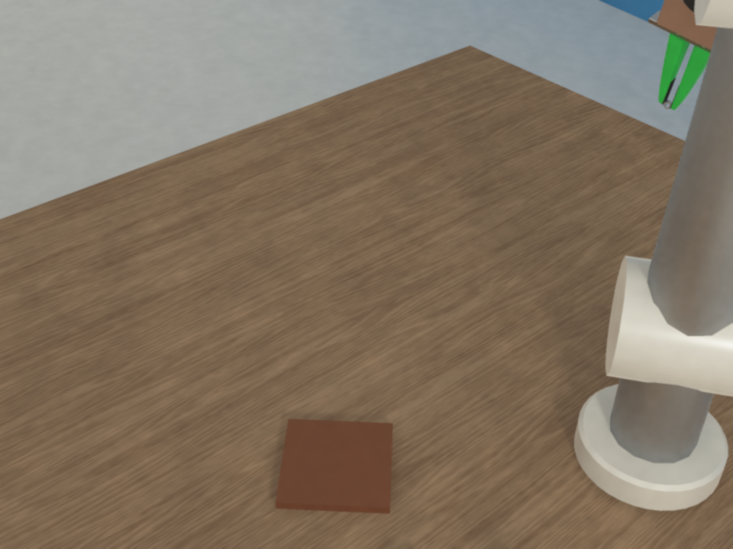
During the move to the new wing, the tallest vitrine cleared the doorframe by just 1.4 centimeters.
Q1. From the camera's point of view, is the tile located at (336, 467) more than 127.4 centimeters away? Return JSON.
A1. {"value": false}

